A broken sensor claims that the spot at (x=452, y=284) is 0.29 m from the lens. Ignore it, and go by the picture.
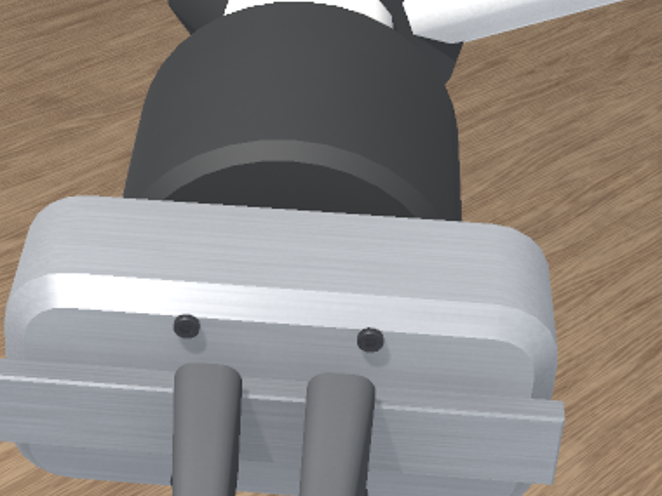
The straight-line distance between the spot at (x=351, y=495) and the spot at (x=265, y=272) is 0.05 m.
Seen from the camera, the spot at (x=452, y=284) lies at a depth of 0.35 m.
